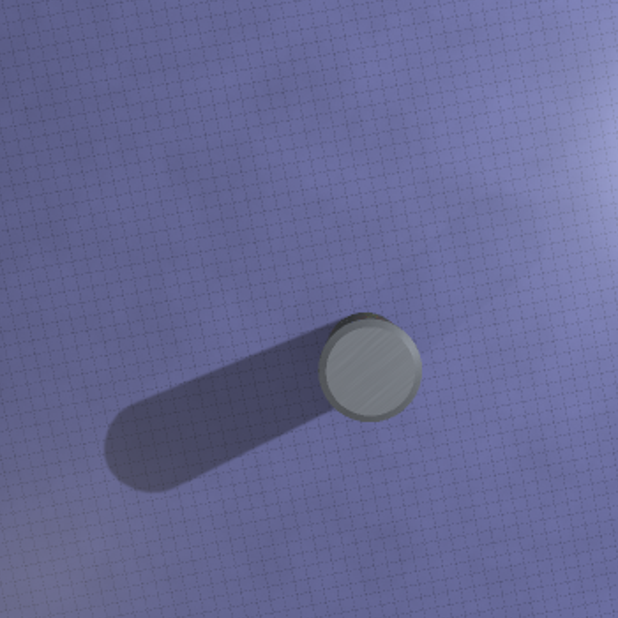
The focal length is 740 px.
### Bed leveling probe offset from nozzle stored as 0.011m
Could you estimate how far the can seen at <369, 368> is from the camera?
0.372m

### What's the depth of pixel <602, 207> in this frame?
0.495m

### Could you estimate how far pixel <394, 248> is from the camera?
0.503m

